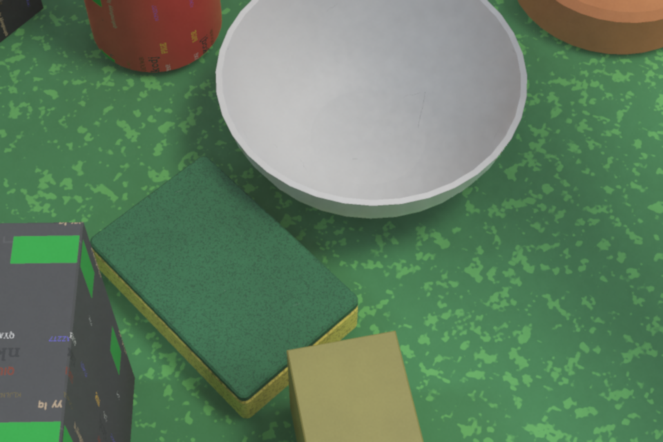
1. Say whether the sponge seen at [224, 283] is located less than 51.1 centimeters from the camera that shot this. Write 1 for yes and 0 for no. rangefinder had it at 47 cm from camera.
1
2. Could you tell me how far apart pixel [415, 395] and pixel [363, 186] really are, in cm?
9.6
